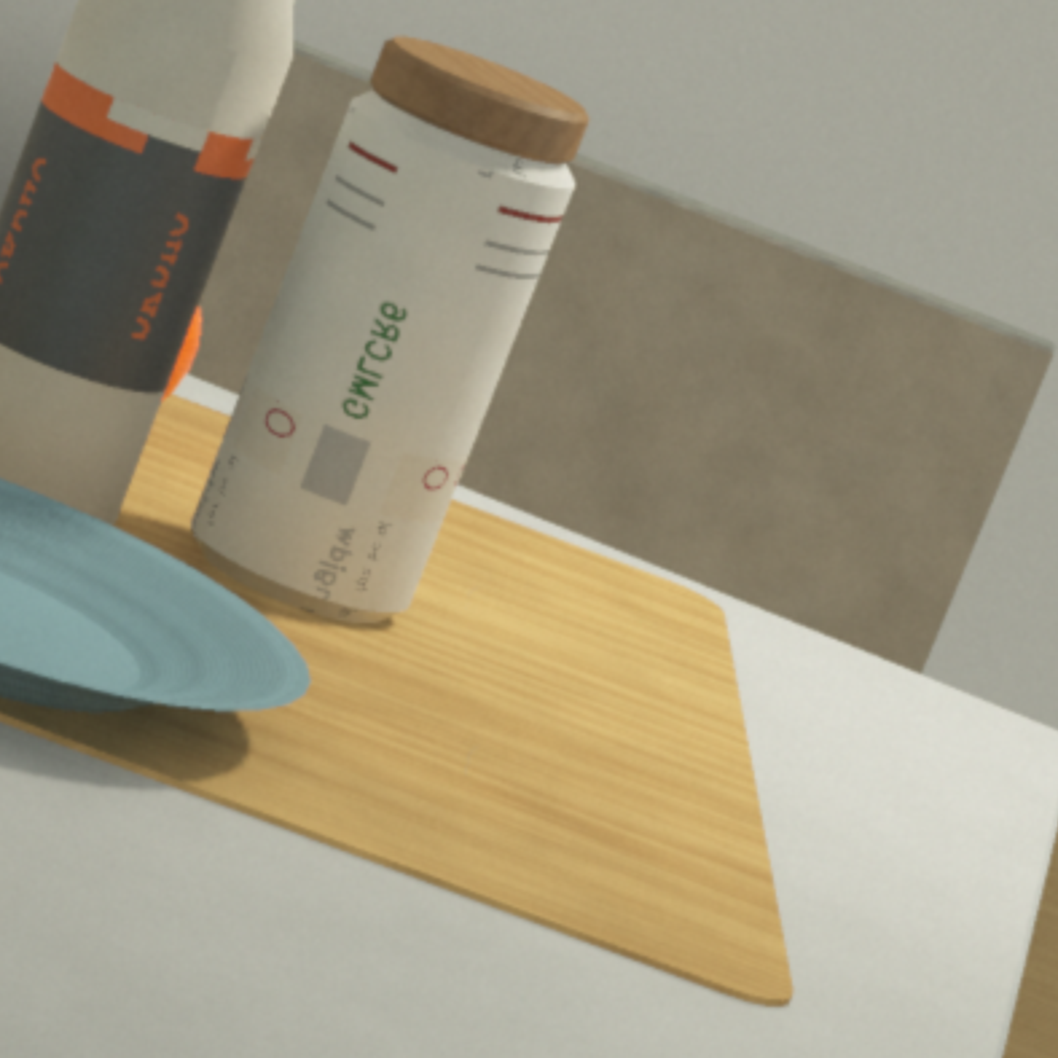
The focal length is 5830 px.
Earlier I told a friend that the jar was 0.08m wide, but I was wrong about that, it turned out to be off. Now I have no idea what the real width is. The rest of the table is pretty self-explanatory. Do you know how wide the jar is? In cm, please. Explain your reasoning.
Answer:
Depth ≈ 158.1 cm
Edge pixels: (280, 290), (498, 375)
Size in the image = √((498 − 280)² + (375 − 290)²) = 234 px
Physical size = depth × size in the image ÷ focal length = 158.1 × 234 ÷ 5830 = 6.3 cm
